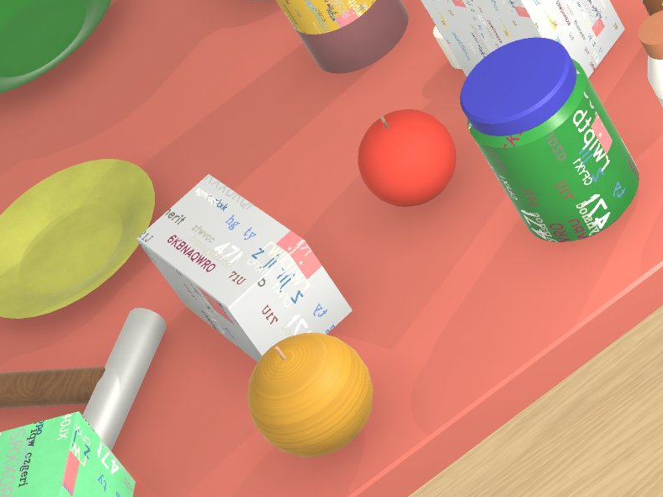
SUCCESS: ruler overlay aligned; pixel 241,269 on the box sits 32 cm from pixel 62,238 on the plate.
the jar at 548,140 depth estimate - 195 cm
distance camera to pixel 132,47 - 248 cm
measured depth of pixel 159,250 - 211 cm
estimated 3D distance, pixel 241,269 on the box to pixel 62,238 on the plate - 32 cm
